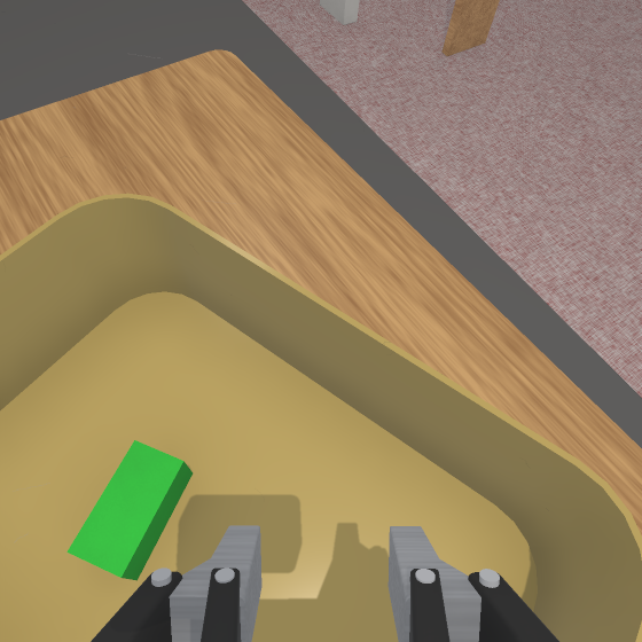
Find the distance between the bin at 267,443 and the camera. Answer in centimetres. around 25 cm
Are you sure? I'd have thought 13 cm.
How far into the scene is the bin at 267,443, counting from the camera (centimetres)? around 25 cm
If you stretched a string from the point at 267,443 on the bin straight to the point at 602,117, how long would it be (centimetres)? around 202.5 cm
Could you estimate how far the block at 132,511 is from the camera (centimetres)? around 20.8 cm
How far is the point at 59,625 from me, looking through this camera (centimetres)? around 20.6 cm
